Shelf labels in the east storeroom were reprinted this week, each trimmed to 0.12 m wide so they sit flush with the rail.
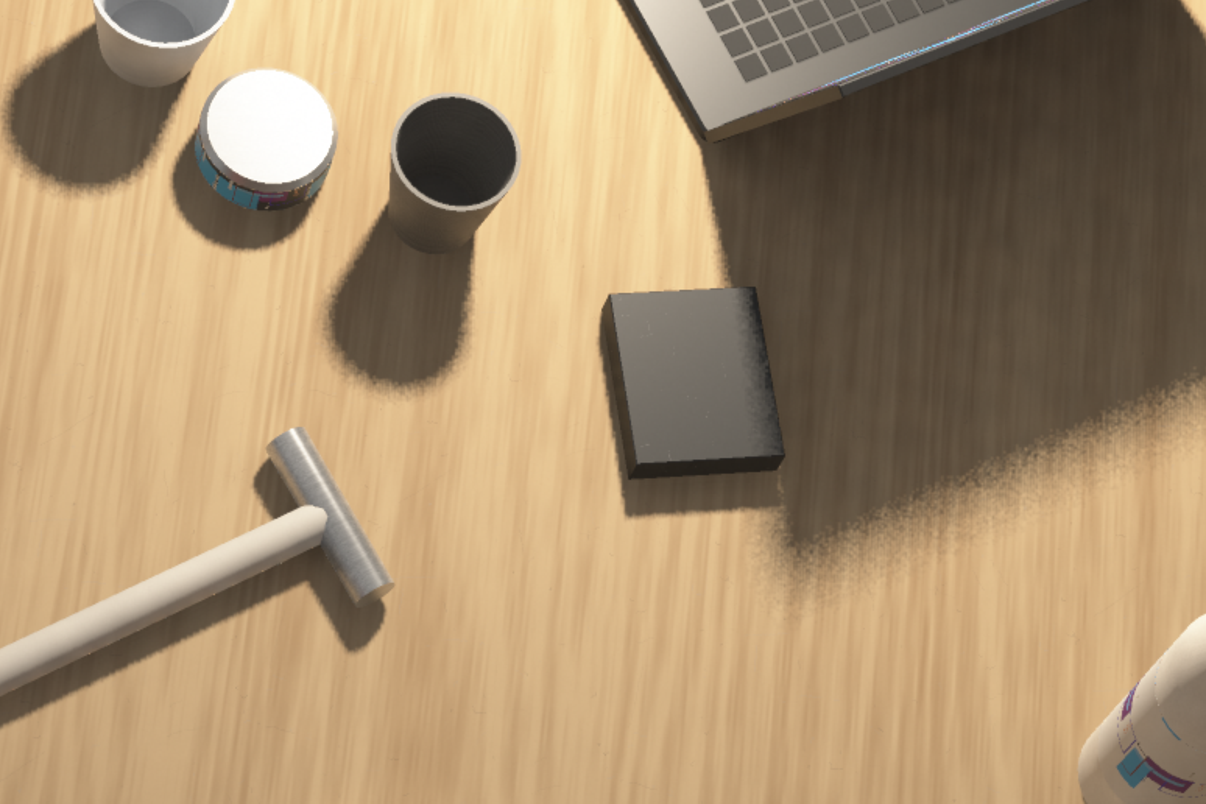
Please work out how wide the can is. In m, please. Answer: ~0.08 meters
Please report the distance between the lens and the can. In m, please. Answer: ~2.68 meters
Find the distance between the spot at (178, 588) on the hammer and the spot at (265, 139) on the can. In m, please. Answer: ~0.29 meters
